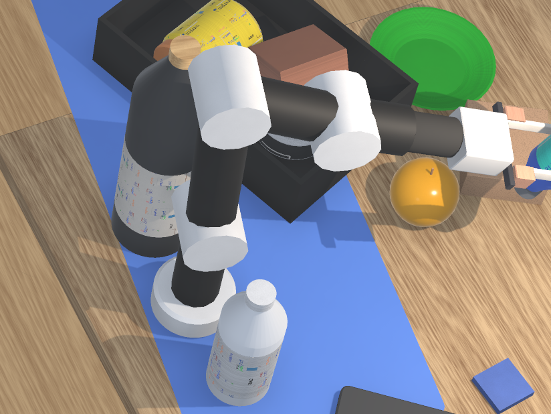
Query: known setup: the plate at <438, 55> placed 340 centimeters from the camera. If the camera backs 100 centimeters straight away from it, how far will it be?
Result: It works out to 440 centimeters.
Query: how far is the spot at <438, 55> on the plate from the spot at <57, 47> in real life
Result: I get 55 centimeters.
